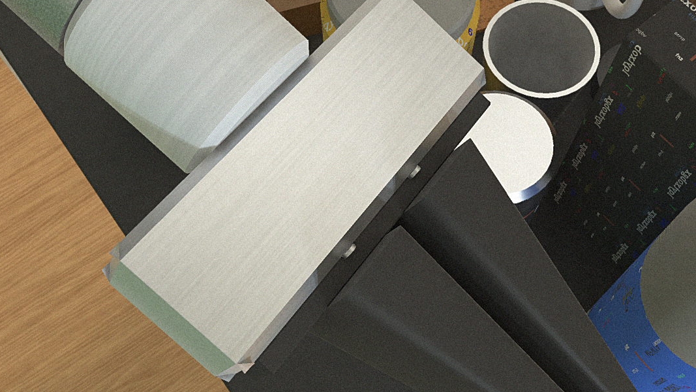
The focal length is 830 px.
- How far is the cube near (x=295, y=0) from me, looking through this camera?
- Approx. 22.3 inches
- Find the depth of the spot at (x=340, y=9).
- Approx. 17 inches
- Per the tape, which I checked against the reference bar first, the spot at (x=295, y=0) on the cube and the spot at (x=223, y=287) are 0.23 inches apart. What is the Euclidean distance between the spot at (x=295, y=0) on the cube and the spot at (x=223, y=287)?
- It looks closer to 15.2 inches, so I'd double-check that 0.23 inches.
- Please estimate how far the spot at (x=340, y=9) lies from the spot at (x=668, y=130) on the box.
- Approx. 6.9 inches
